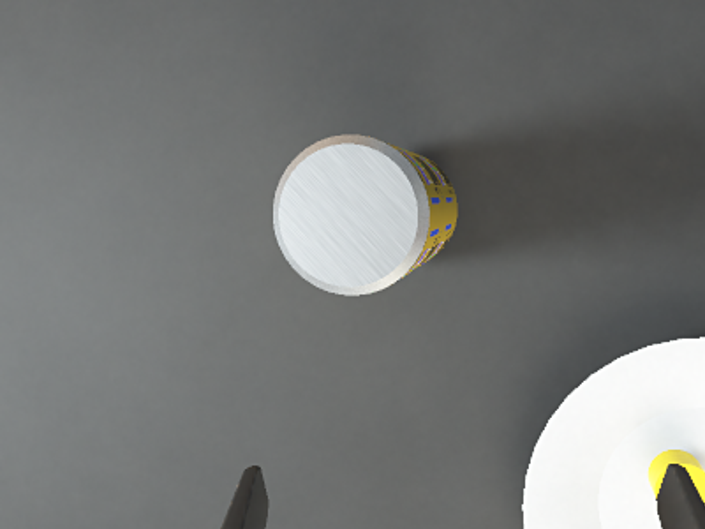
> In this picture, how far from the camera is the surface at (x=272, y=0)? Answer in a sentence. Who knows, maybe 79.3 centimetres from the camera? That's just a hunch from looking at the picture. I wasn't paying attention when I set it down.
The camera is 40.5 centimetres from the surface at (x=272, y=0).
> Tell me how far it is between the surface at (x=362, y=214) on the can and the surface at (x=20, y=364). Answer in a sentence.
The distance is about 29.9 centimetres.
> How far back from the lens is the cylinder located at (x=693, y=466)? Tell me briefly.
34.7 centimetres from the camera.
